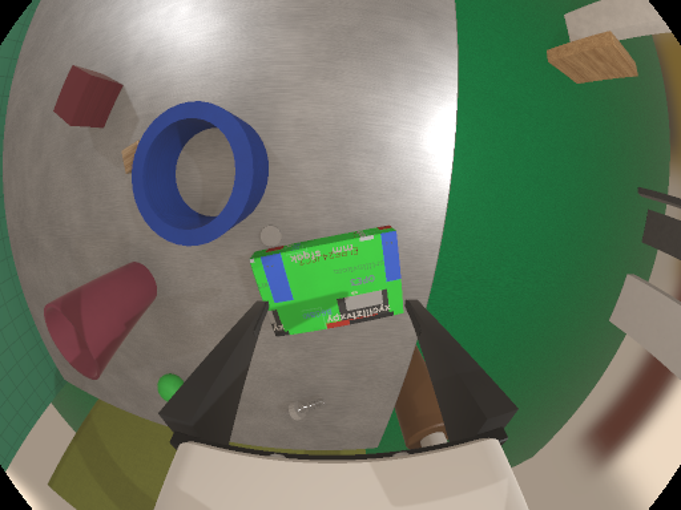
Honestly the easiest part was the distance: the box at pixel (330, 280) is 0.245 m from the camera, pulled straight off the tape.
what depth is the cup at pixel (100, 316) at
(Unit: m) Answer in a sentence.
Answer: Seen from the camera, the cup at pixel (100, 316) lies at a depth of 0.149 m.
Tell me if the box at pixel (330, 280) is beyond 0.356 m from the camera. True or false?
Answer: False
